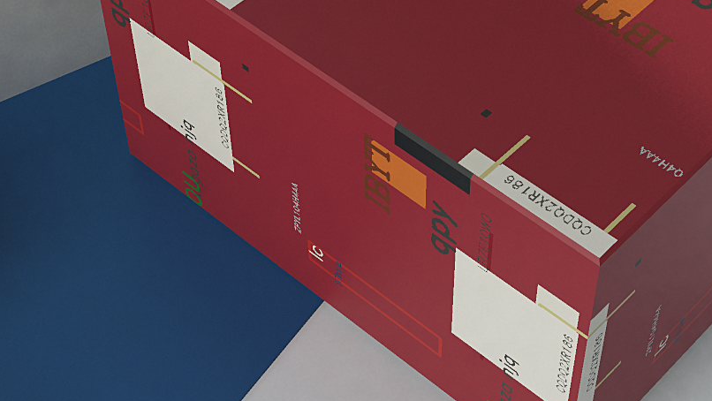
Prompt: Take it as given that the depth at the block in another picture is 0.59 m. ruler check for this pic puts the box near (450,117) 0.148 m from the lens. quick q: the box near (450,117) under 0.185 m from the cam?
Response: yes

